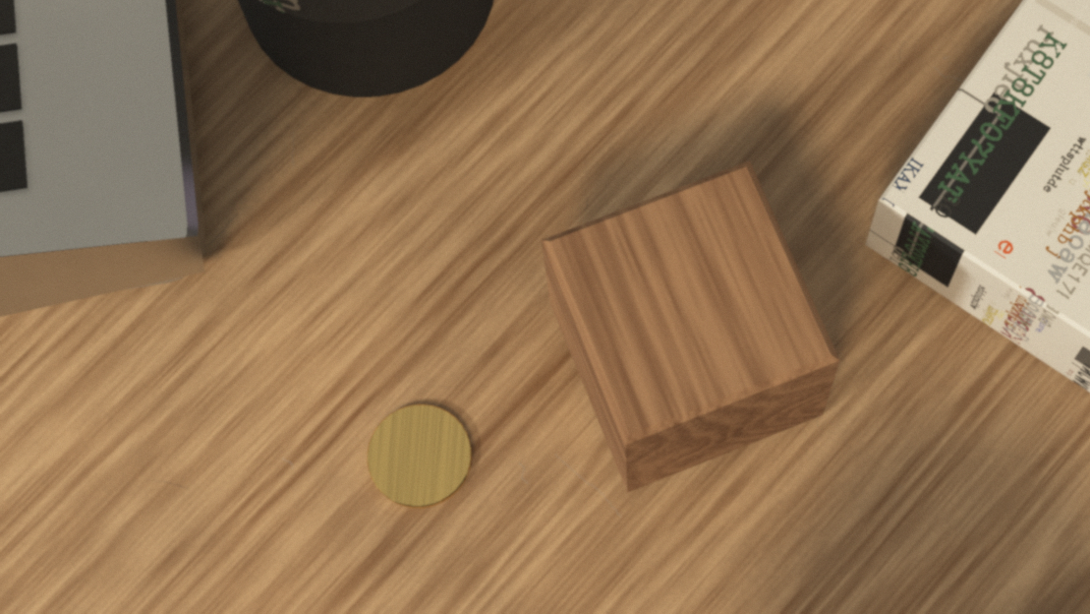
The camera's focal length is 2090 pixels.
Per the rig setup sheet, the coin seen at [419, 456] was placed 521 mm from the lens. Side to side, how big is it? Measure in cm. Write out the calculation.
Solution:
Depth: about 52.1 cm, as given
Edges: (367, 456), (471, 456)
Size in the image = 471 - 367 = 104 px
Real size = depth * size in the image / focal length = 52.1 * 104 / 2090 = 2.6 cm
